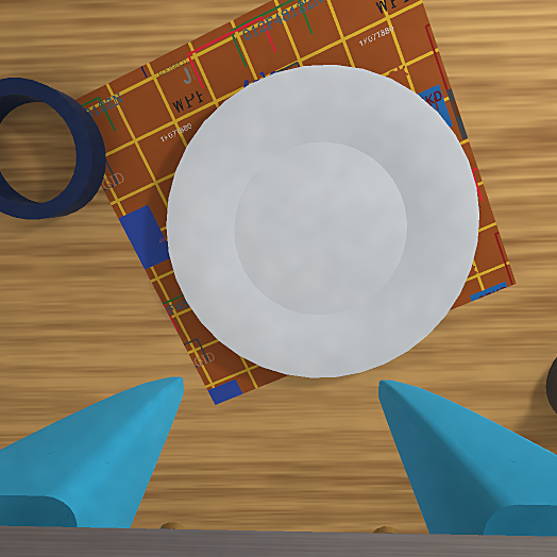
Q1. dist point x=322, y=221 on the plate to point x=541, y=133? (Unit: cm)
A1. 17.7 cm

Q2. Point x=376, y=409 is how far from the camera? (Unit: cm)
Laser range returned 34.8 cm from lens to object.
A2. 34.8 cm

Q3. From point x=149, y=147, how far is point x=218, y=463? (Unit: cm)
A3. 28 cm

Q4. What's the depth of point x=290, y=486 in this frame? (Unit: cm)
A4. 36.6 cm

